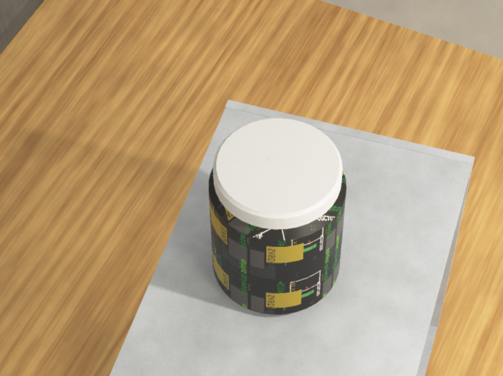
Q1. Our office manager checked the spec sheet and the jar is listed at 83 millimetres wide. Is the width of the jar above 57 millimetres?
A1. yep

